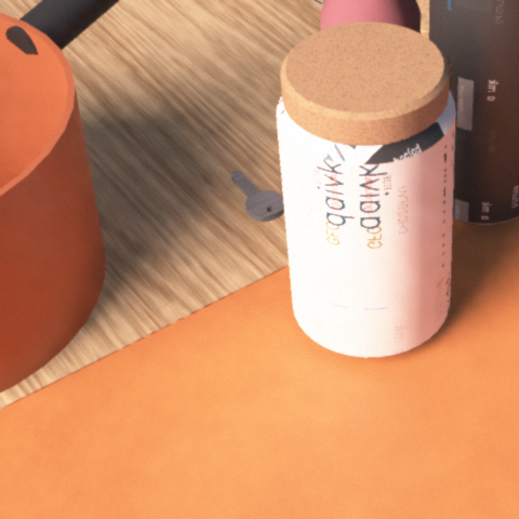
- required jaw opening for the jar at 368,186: 7 centimeters
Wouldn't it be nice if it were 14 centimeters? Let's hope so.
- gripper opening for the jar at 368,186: 7 centimeters
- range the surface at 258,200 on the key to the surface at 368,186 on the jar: 15 centimeters
